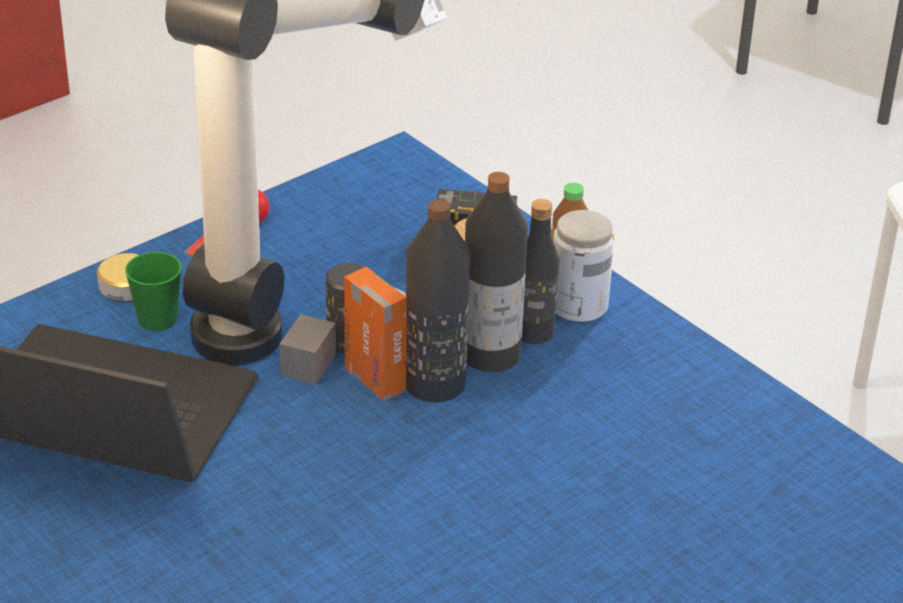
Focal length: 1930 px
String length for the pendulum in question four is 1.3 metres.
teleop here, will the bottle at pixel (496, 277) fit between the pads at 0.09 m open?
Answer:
yes
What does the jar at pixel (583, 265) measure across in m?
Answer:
0.08 m
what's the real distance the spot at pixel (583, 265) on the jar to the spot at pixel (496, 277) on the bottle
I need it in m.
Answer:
0.19 m
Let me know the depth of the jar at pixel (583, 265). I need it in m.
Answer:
2.85 m
